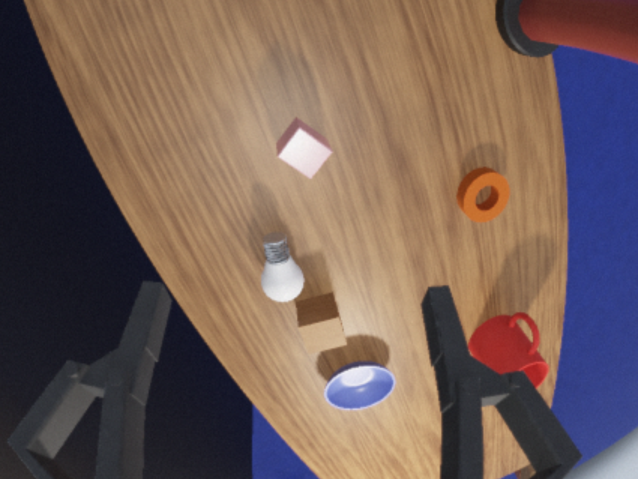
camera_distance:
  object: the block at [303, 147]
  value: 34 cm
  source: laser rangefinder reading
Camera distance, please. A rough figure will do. 34 cm
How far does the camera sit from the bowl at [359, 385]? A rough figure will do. 57 cm
